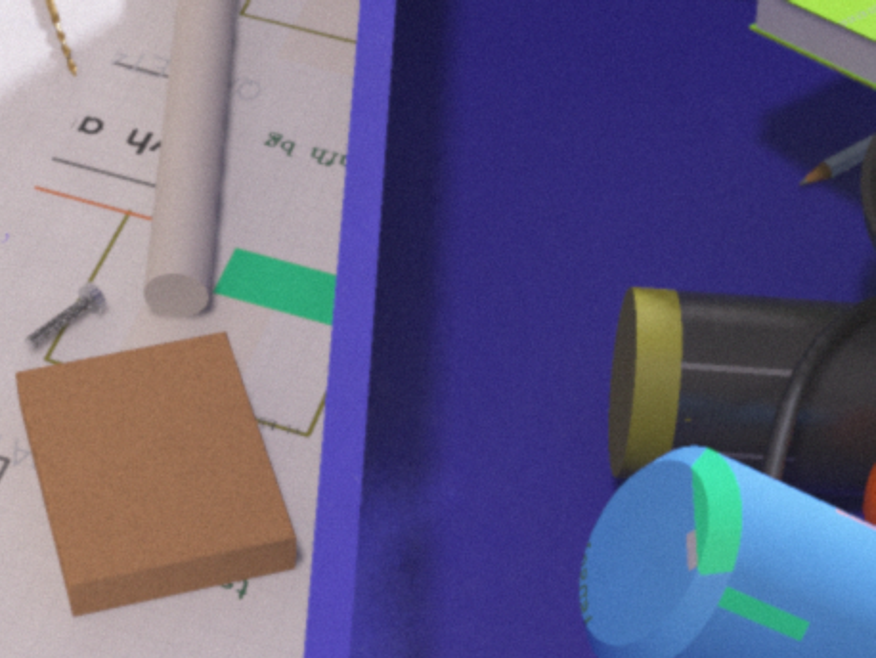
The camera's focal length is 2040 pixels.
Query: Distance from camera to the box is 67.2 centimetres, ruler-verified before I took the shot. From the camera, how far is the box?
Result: 67.2 centimetres
